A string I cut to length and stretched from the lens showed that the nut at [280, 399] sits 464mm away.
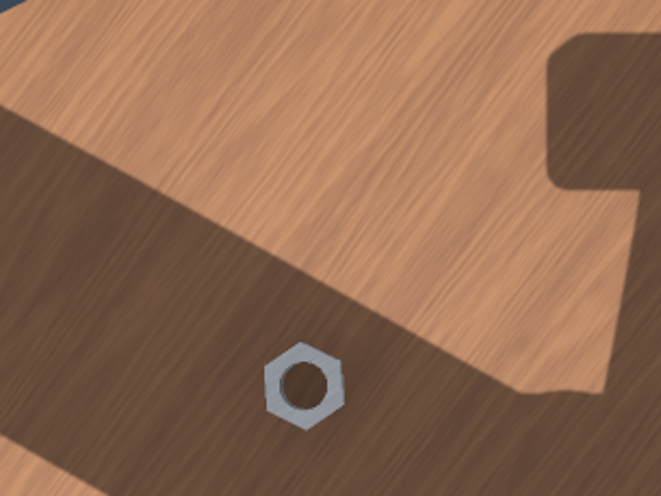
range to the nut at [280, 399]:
464mm
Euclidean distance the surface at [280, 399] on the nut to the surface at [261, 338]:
26mm
